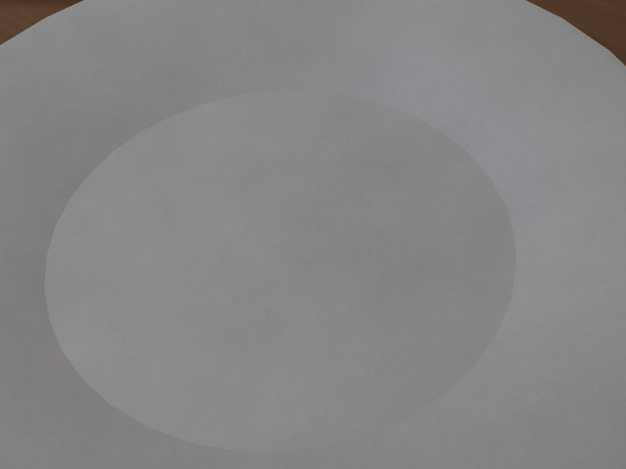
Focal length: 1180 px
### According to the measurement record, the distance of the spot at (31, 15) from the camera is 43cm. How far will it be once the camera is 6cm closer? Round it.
That comes to 37cm.

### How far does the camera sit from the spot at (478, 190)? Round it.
In camera coordinates, the spot at (478, 190) has a depth of 35cm.

